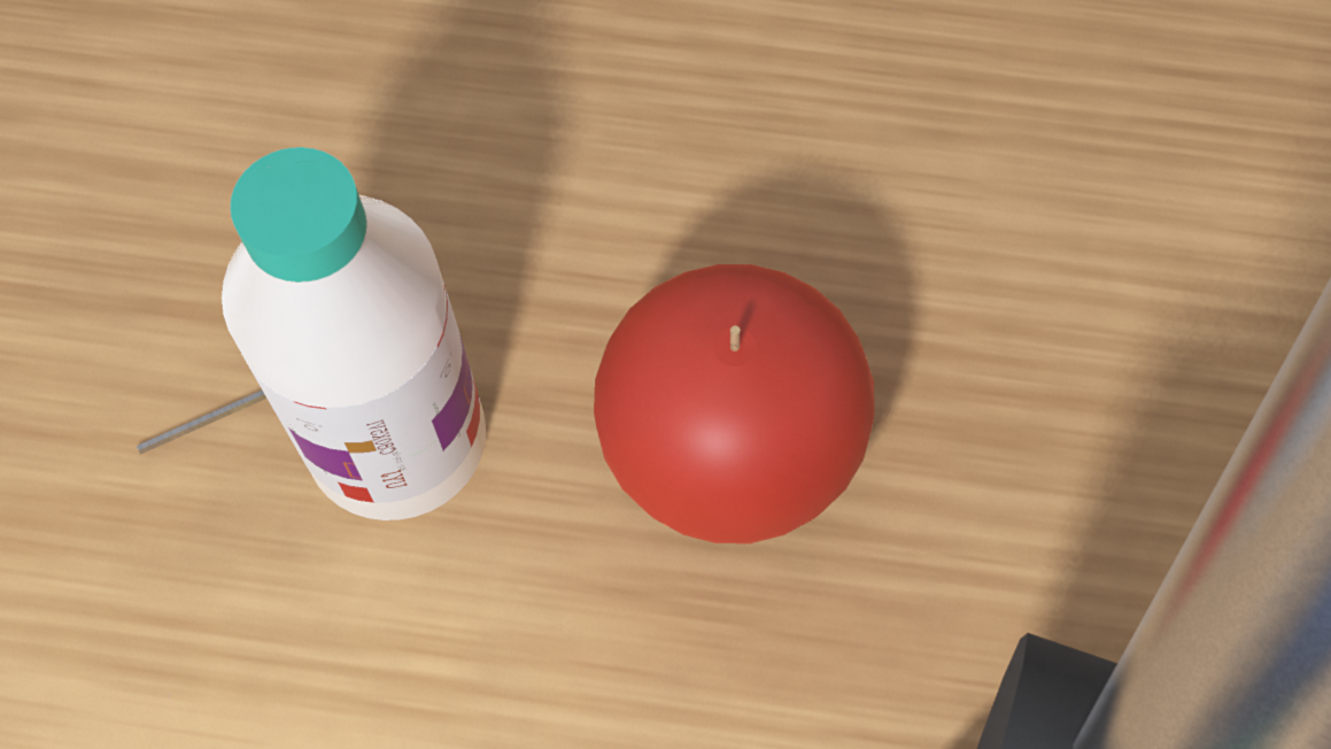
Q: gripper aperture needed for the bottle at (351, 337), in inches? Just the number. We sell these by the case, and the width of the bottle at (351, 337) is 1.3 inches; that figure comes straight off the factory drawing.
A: 1.3
